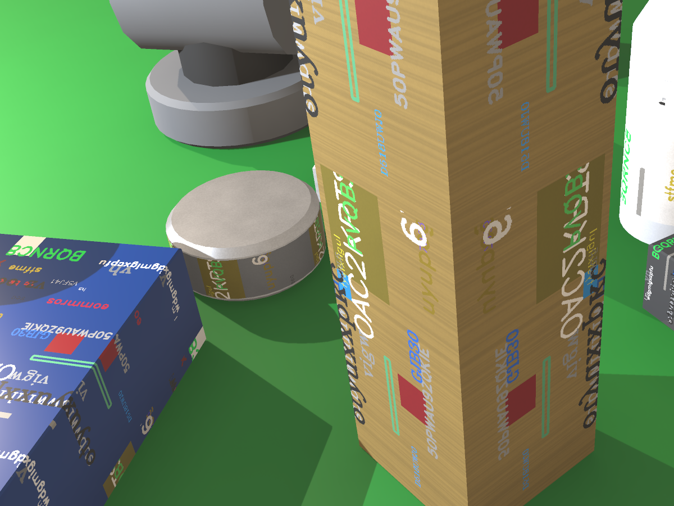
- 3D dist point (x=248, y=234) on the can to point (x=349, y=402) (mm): 109
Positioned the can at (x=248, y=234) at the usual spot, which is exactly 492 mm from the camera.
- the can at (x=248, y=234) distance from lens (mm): 492
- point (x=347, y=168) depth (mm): 302
